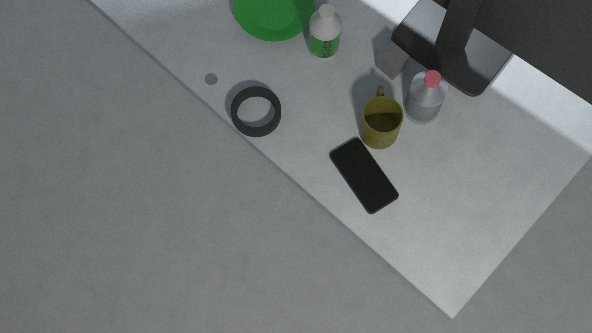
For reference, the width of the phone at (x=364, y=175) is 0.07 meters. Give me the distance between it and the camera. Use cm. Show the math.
Physical size ≈ 7.0 cm (given)
Endpoints: (349, 185), (378, 165)
Apparent size = √((378 − 349)² + (185 − 165)²) = 35 px
Focal length ≈ 810 px
Distance = focal length × physical size ÷ apparent size = 810 × 7.0 ÷ 35 = 162.0 cm
